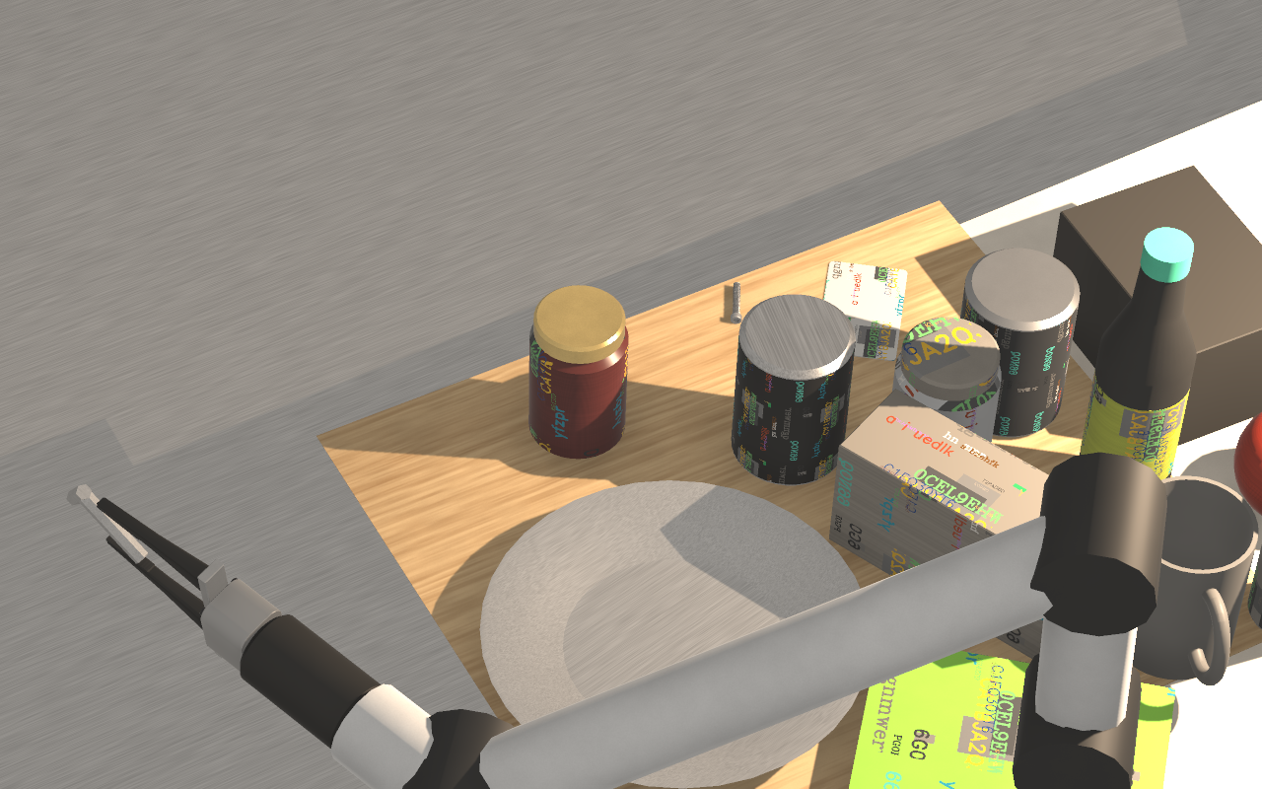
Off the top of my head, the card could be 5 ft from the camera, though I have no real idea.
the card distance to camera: 8 ft.
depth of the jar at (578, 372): 7 ft.
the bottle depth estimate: 7 ft.
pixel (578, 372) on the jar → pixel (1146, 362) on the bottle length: 1 ft.
